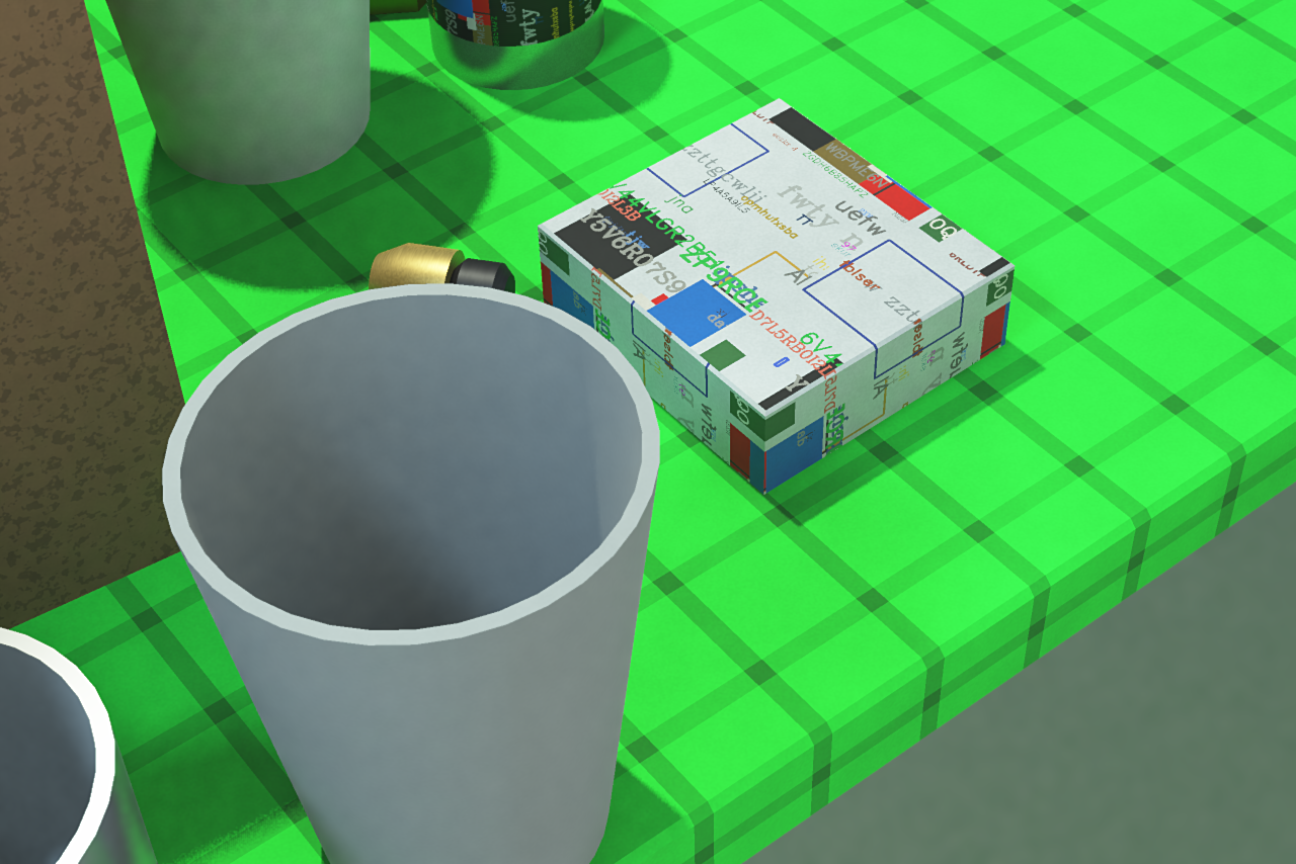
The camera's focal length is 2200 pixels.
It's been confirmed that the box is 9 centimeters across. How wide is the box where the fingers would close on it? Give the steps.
Actual size = 9.0 cm (as stated)
So the width is 9.0 cm.
